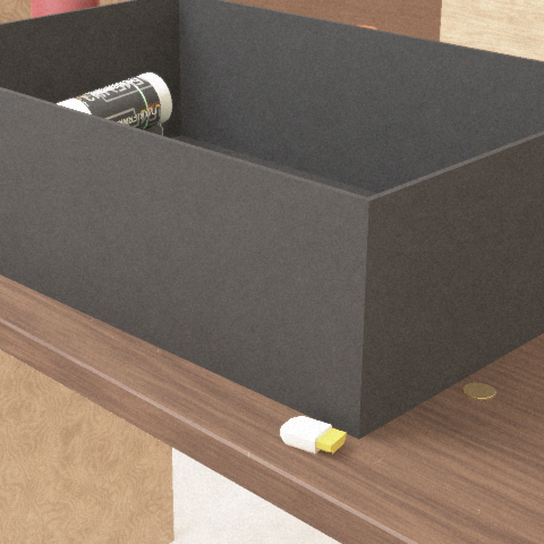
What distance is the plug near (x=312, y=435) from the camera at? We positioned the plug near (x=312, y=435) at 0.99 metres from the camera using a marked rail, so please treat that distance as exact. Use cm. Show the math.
Depth = 99.0 cm (from the question)
Answer: 99.0 cm
